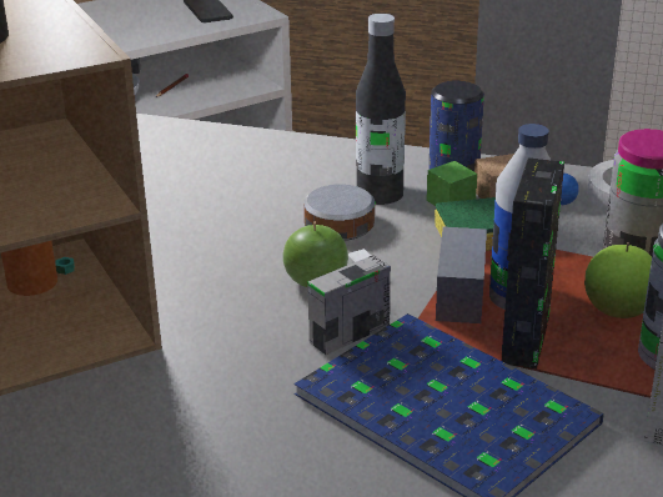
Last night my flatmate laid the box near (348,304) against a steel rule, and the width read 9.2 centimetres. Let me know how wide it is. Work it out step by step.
Actual size ≈ 9.2 cm, as given
There's nothing to calculate: the width is 9.2 cm.
